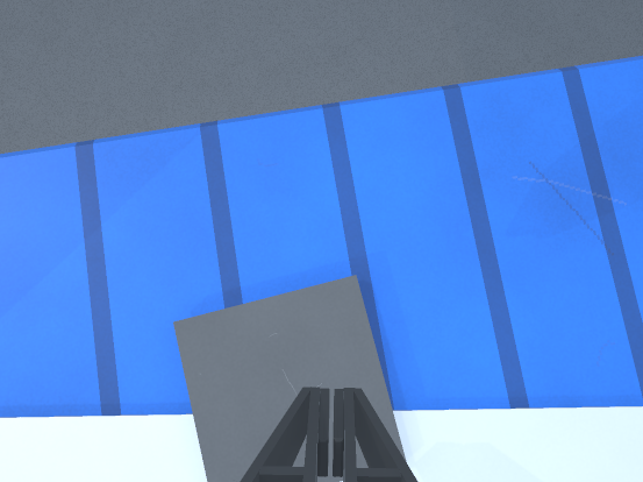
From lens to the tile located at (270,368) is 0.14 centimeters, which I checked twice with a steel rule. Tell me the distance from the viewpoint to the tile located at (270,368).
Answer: I think there's been a mix-up: it looks like 15.3 centimeters, not 0.14 centimeters.
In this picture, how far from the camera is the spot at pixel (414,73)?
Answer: around 106.6 centimeters
